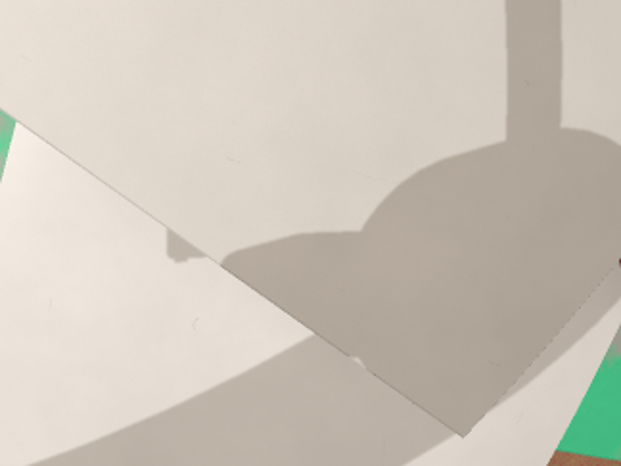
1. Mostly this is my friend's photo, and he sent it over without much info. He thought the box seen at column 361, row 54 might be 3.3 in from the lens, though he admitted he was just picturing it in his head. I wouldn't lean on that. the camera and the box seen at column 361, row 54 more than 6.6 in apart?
Yep.
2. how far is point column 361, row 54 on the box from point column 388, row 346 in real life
3.9 in.
